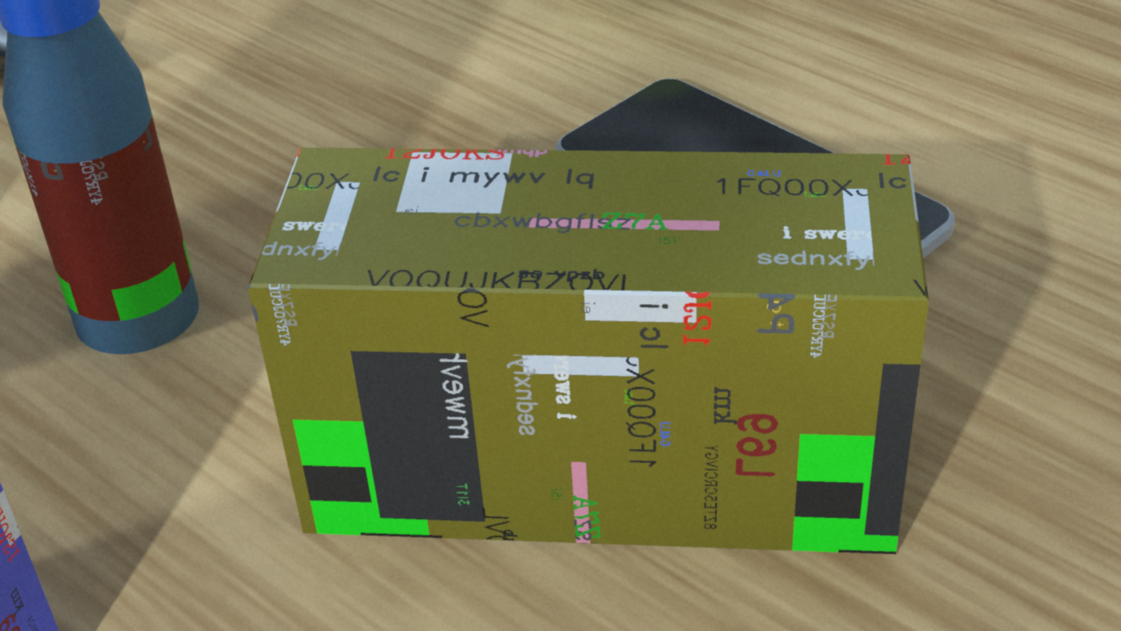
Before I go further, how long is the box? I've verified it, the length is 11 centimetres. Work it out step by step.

Physical span = 11.0 cm (given)
So the length is 11.0 cm.
